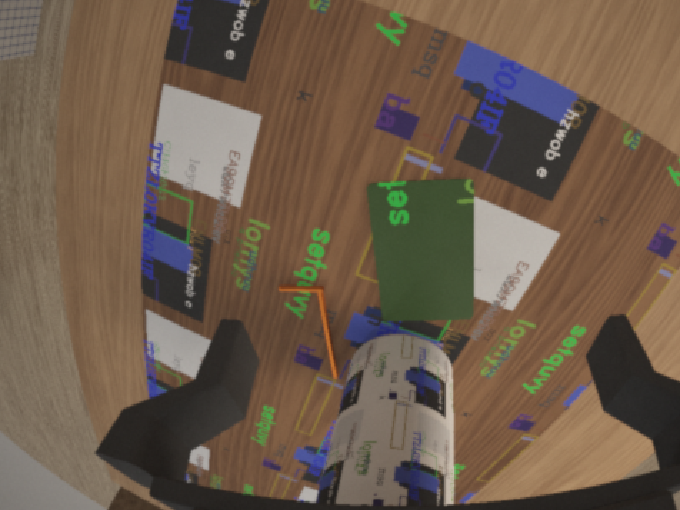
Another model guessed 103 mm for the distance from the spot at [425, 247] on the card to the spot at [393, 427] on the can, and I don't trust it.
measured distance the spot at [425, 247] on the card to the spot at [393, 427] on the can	94 mm
